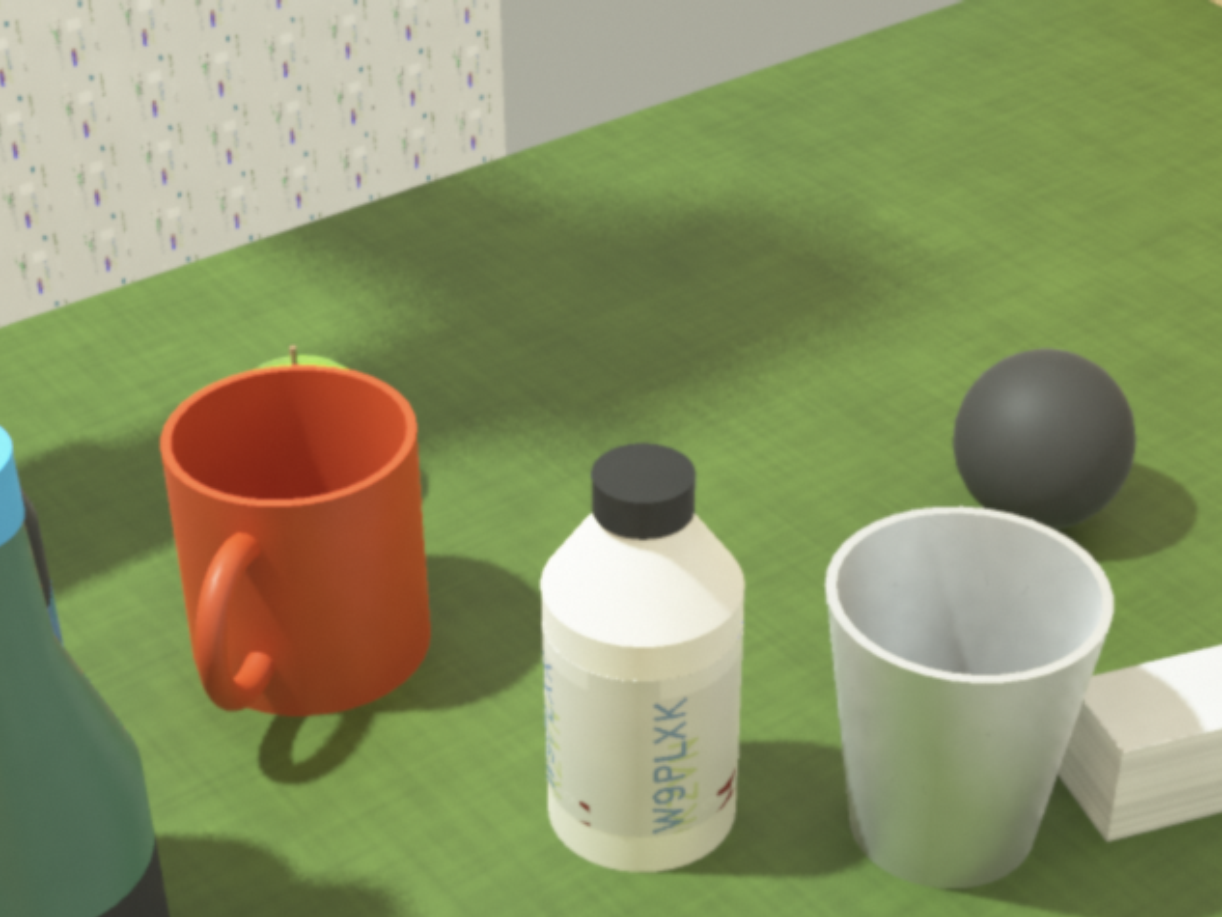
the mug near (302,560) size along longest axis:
11.9 cm
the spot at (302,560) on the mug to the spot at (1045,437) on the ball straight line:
26.7 cm
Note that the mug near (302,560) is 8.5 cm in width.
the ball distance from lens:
86.6 cm
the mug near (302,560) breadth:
8.5 cm
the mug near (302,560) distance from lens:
77.9 cm
